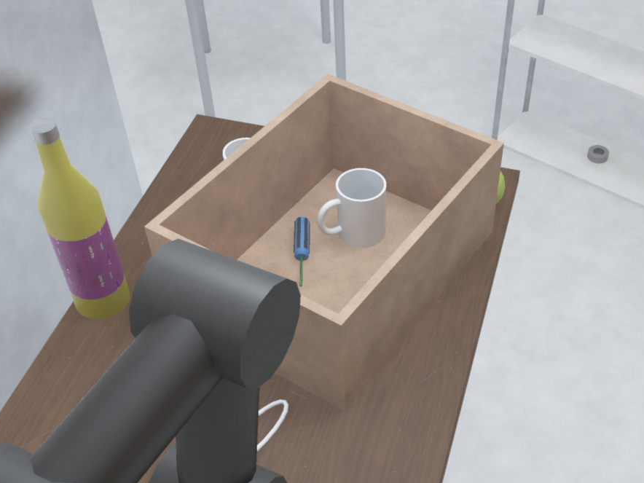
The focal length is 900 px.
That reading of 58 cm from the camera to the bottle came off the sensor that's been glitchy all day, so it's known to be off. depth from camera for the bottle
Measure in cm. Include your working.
True span ≈ 7.6 cm
Edges: (45, 228), (103, 206)
Span in the image = √((103 − 45)² + (228 − 206)²) = 62 px
Distance from the camera = focal length × true span ÷ span in the image = 900 × 7.6 ÷ 62 = 110.3 cm
